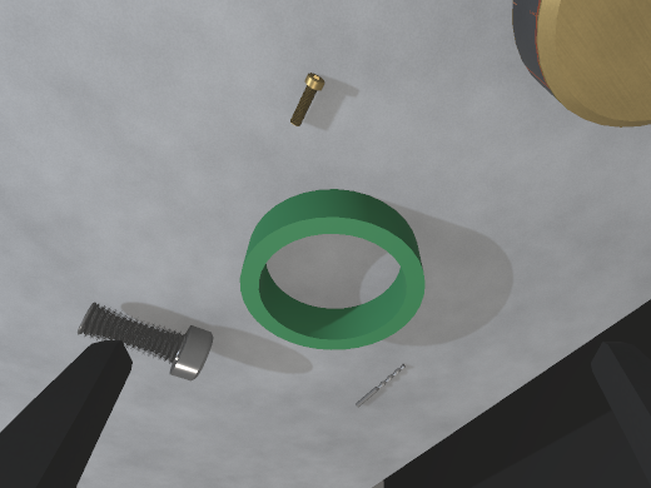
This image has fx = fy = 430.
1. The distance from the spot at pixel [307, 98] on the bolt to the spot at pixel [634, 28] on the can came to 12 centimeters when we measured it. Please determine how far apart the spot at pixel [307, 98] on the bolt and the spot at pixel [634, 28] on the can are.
You said it's 12 centimeters.
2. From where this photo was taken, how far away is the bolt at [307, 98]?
The depth is 18.5 centimeters.
